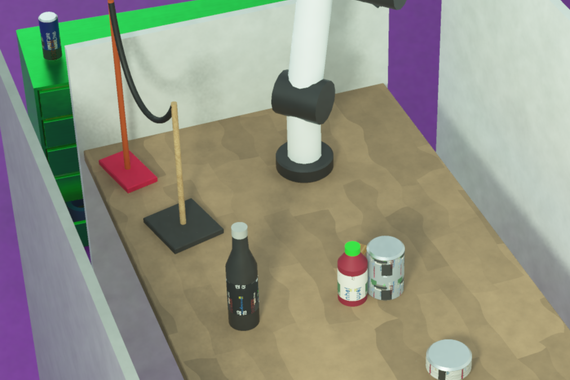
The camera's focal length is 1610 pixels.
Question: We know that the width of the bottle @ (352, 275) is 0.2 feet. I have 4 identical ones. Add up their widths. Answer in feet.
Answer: Going by the figure you gave, it's 0.8 feet.

